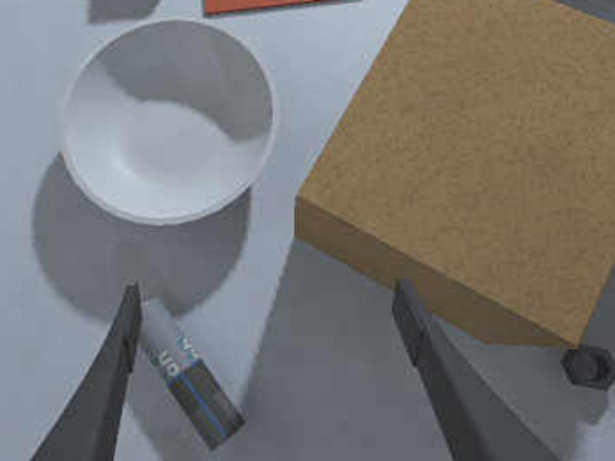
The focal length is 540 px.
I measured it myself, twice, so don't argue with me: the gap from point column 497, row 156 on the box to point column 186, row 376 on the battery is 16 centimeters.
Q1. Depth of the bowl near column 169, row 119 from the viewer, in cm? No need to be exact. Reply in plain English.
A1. 29 centimeters from the camera.

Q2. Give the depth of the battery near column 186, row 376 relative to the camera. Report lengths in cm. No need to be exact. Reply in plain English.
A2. 25 centimeters from the camera.

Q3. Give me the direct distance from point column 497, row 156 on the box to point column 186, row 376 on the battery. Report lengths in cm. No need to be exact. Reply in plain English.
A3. The answer is 16 centimeters.

